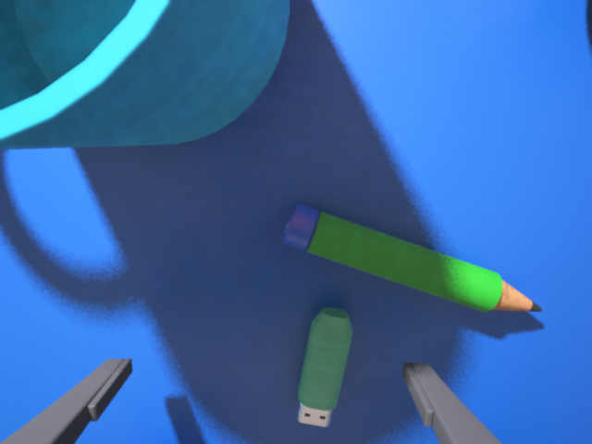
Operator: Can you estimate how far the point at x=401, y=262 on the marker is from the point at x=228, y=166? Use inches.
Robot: approx. 2.7 inches
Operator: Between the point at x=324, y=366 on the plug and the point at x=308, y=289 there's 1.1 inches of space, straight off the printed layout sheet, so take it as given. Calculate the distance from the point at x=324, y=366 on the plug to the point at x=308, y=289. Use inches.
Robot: 1.1 inches
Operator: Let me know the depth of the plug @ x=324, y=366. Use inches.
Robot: approx. 5.3 inches
